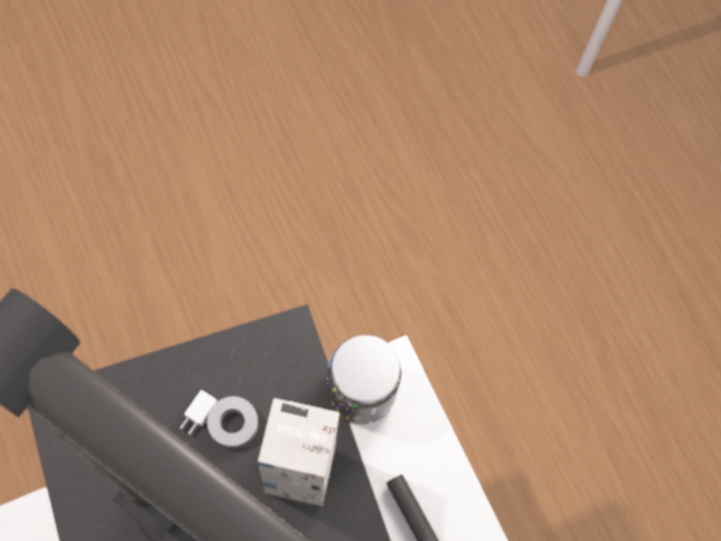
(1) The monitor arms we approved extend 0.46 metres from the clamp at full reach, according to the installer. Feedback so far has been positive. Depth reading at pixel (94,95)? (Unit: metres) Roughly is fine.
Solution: Roughly 2.23 metres.
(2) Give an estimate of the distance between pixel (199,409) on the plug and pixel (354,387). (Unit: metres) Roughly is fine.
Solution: 0.21 metres
